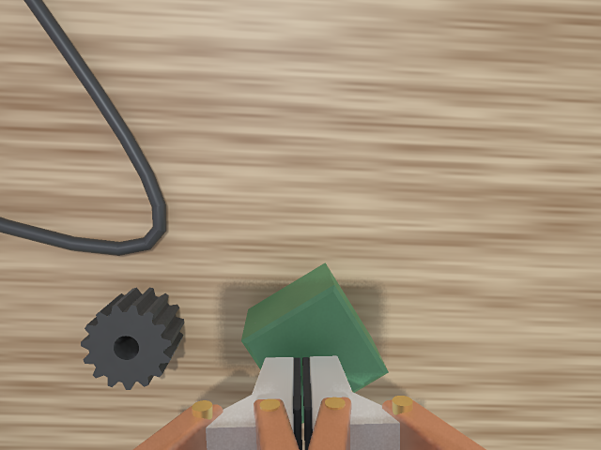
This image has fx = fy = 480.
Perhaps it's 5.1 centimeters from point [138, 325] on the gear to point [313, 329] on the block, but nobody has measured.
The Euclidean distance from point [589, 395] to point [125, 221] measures 18.7 centimeters.
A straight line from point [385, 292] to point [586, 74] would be 10.4 centimeters long.
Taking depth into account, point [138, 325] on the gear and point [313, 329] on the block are 5.7 centimeters apart.
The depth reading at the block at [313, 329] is 14.3 centimeters.
